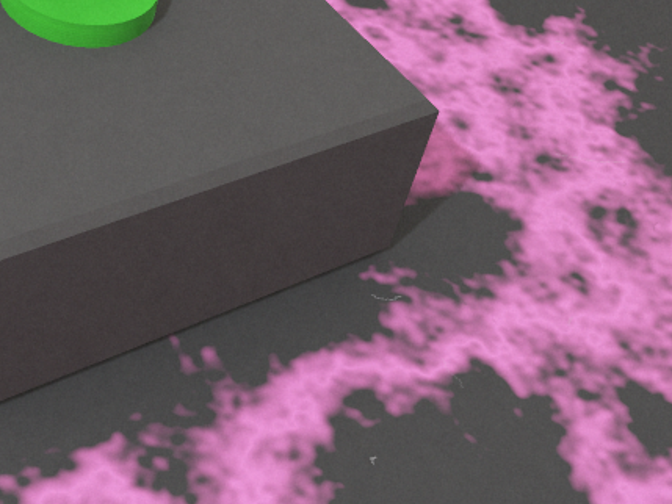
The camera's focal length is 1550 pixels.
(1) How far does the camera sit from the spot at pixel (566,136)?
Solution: Around 0.356 metres.
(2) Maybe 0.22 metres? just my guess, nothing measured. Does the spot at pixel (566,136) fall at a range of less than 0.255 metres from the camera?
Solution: No.
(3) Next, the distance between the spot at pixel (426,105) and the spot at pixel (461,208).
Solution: Around 0.047 metres.
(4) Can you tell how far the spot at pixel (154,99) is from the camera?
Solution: Around 0.268 metres.
